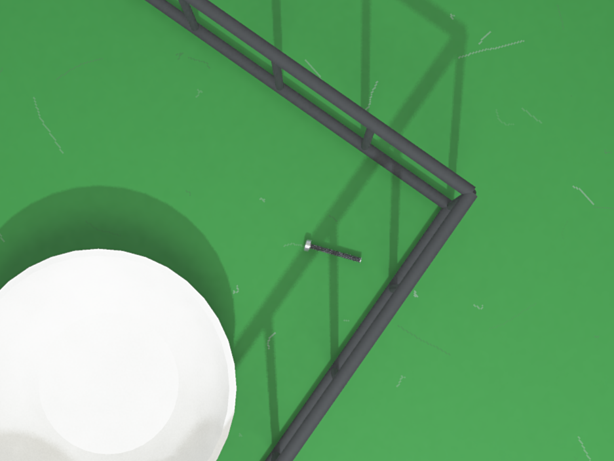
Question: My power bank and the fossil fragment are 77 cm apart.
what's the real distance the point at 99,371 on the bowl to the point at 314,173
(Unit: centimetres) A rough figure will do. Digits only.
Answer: 14

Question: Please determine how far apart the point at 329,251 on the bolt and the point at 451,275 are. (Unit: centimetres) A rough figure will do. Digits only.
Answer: 6

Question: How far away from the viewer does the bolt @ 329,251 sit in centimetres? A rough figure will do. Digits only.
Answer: 60

